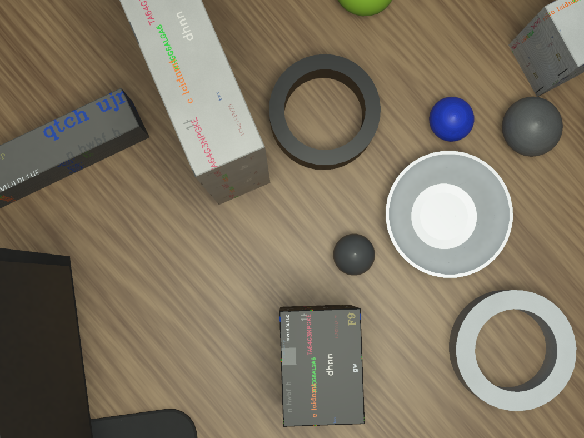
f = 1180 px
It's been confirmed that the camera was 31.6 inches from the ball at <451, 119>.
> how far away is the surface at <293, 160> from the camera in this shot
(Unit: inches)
about 32.7 inches
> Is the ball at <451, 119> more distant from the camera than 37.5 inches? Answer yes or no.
no
